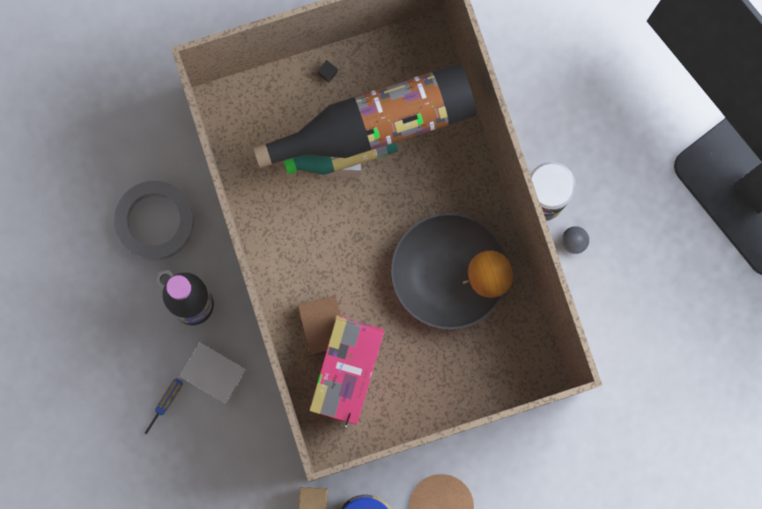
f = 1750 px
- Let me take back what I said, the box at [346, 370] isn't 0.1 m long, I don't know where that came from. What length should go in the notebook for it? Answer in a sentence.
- The span of the box at [346, 370] along its longest direction is 0.14 m.
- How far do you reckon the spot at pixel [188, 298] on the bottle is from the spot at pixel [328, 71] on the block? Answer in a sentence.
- The 3D distance between the spot at pixel [188, 298] on the bottle and the spot at pixel [328, 71] on the block comes to 0.43 m.
